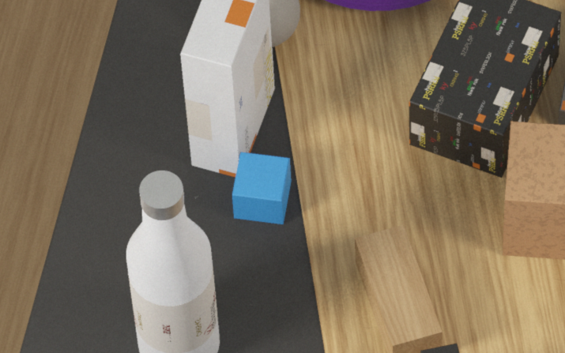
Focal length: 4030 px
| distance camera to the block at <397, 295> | 293 cm |
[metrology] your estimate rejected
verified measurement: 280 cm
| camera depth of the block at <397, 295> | 280 cm |
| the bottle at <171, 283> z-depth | 270 cm |
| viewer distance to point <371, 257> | 282 cm |
